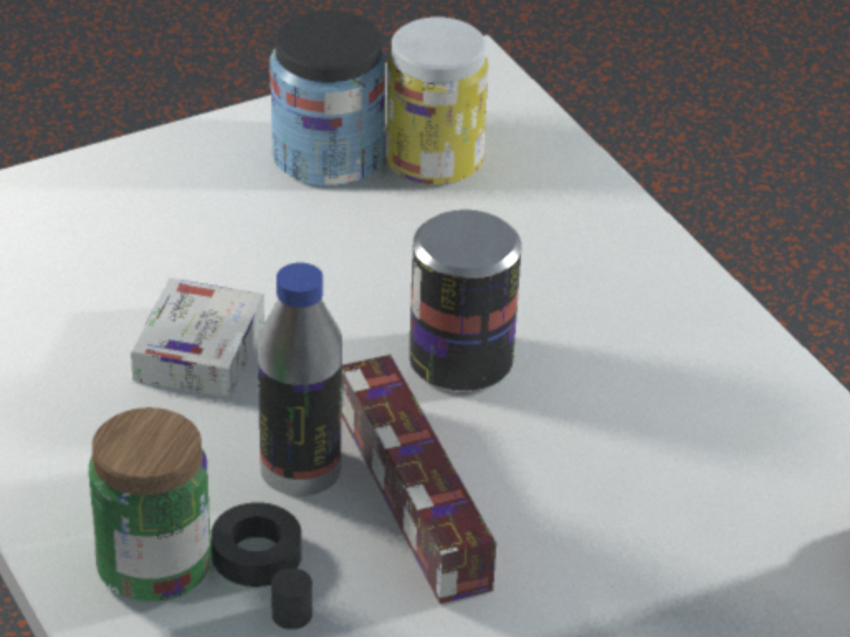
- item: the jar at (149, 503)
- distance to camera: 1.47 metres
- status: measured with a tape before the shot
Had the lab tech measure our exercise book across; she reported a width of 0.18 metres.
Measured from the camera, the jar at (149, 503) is 1.47 metres away.
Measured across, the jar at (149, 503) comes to 0.07 metres.
